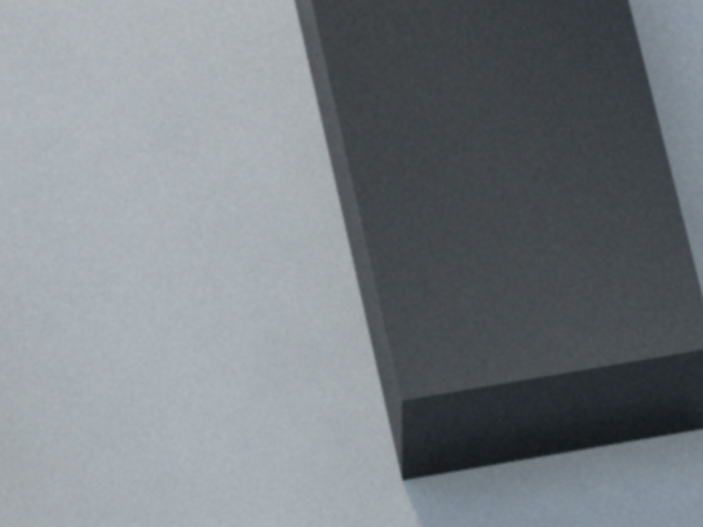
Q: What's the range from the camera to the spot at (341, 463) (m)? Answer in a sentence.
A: The distance between the lens and the spot at (341, 463) is 1.43 m.
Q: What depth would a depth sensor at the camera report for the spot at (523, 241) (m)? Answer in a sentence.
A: The z-distance from the camera to the spot at (523, 241) is 1.42 m.
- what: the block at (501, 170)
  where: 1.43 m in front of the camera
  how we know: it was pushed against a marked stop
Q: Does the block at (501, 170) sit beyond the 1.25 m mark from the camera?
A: yes
